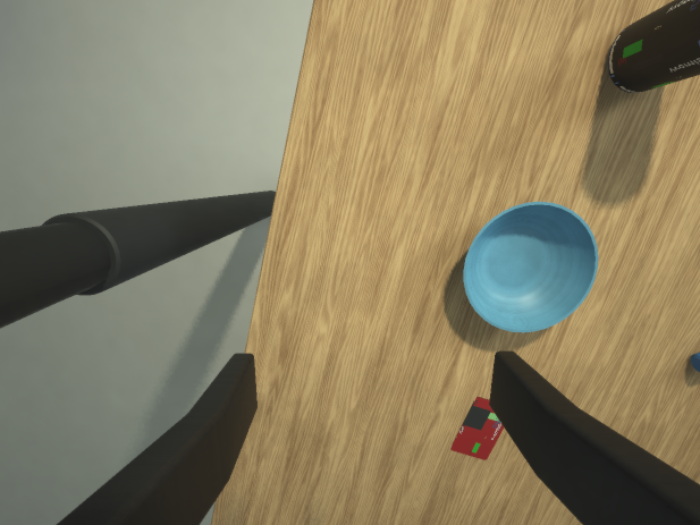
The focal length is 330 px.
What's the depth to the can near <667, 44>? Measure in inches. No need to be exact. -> 11 inches
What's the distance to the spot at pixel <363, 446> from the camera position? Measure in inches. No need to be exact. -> 17 inches
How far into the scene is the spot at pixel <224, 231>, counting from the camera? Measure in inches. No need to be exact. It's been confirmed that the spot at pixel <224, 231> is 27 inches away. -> 27 inches
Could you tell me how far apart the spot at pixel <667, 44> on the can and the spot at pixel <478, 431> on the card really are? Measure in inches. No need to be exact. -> 18 inches
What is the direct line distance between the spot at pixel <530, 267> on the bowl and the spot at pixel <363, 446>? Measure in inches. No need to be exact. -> 12 inches
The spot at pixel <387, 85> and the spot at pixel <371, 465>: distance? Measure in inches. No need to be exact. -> 19 inches
